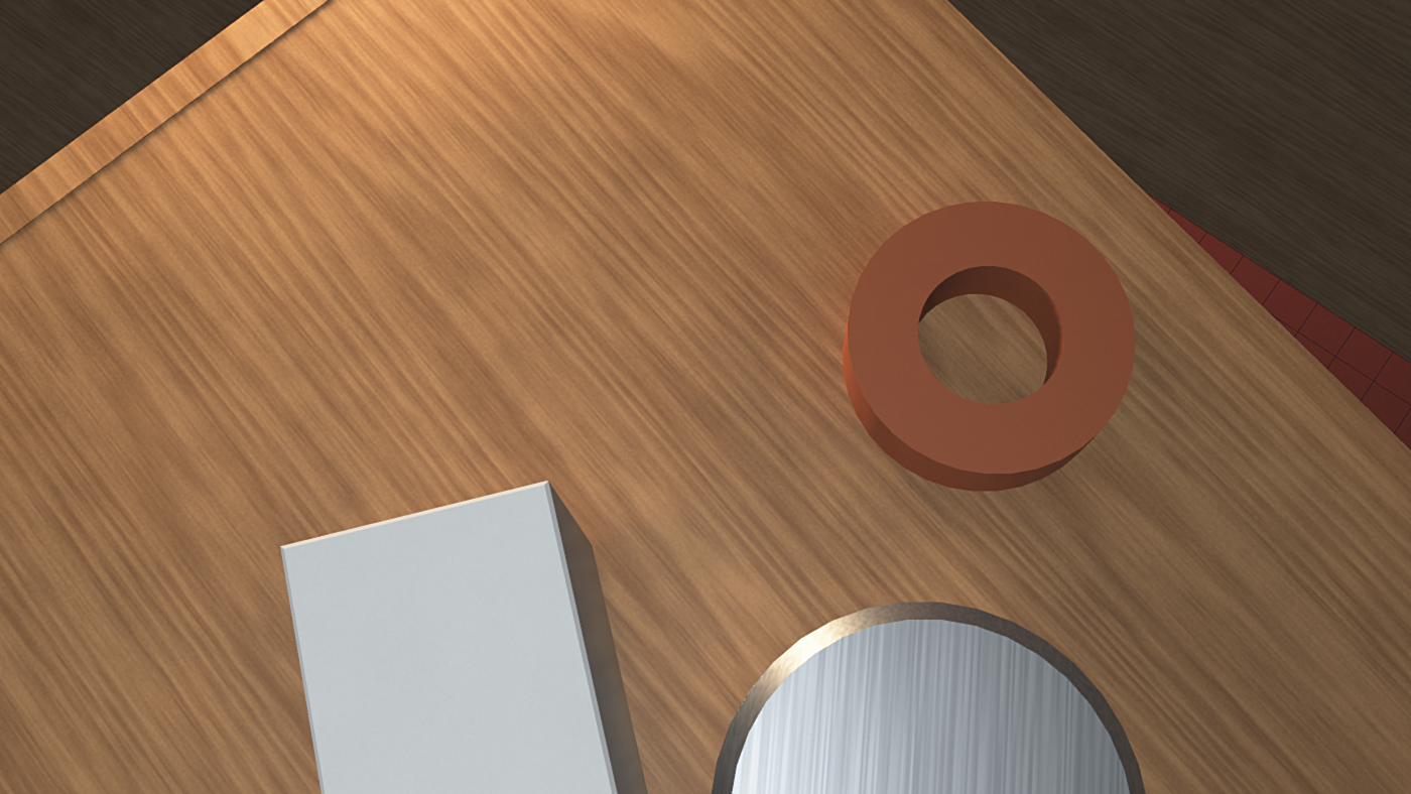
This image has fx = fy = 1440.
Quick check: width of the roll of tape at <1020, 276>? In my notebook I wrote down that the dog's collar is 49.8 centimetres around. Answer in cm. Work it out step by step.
Distance from the camera ≈ 32.1 cm
Edge pixels: (880, 448), (1088, 241)
Apparent size = sqrt((1088 - 880)^2 + (448 - 241)^2) = 293 px
Physical size = distance from the camera * apparent size / focal length = 32.1 * 293 / 1440 = 6.5 cm
